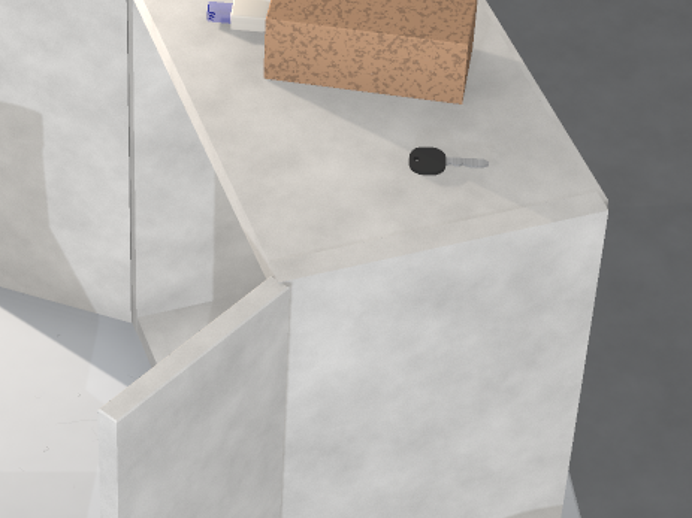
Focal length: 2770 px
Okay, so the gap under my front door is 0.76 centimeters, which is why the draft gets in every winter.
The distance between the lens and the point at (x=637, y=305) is 321 centimeters.
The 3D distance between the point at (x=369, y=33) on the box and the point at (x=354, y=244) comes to 14 centimeters.
